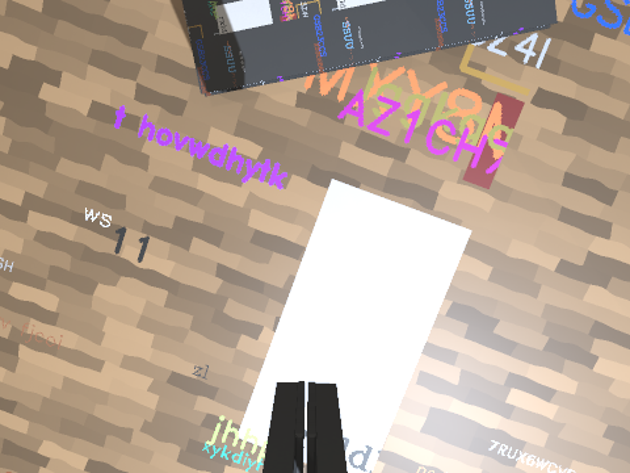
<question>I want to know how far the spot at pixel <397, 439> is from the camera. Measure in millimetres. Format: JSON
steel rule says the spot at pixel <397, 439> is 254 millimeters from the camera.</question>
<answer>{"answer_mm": 254}</answer>
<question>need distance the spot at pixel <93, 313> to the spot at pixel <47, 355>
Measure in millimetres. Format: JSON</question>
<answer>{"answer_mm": 34}</answer>
